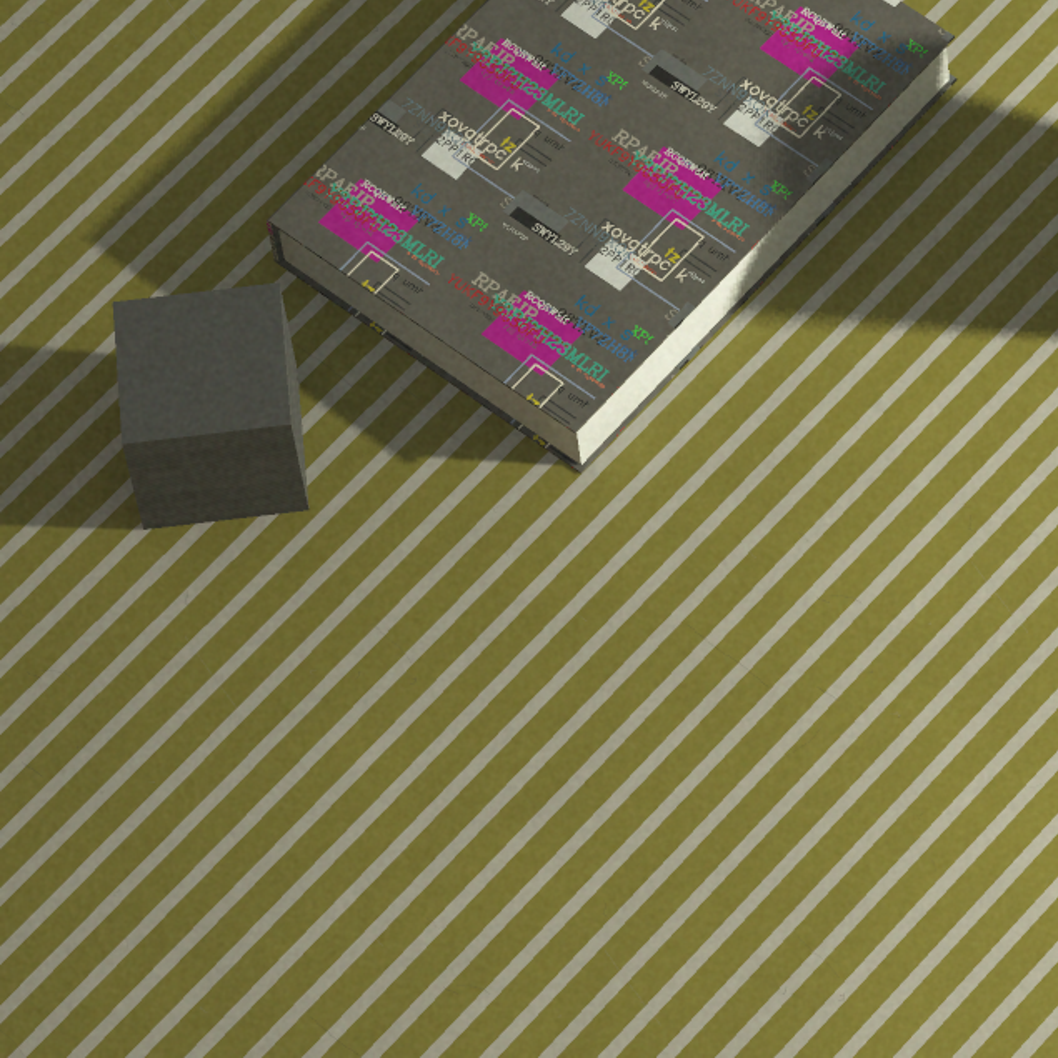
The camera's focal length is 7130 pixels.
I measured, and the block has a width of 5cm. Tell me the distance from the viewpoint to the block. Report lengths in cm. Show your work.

Physical size ≈ 5.0 cm (as stated)
Edge pixels: (120, 416), (299, 395)
Size in pixels = √((299 - 120)² + (416 - 395)²) = 180 px
Distance from the camera = focal length · physical size / size in pixels = 7130 · 5.0 / 180 = 198.1 cm
